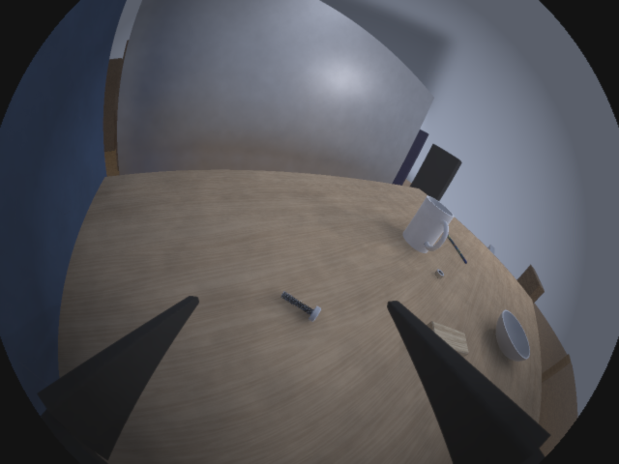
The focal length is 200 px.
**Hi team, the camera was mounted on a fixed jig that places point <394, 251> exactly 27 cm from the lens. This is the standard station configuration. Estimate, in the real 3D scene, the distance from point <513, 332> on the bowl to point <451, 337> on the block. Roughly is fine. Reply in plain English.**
I get 21 cm.

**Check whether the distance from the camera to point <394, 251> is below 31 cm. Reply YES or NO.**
YES

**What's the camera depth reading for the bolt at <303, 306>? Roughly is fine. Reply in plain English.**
The camera is 15 cm from the bolt at <303, 306>.

